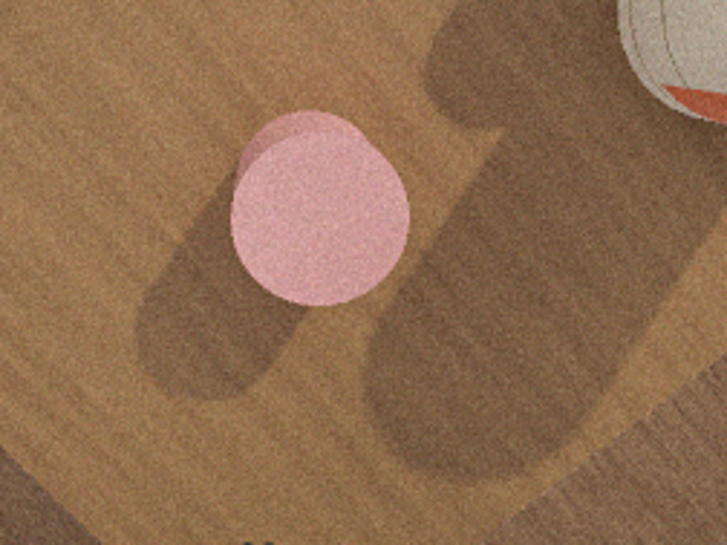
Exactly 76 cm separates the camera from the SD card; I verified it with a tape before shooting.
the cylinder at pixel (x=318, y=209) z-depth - 20.8 cm
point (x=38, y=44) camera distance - 23.6 cm
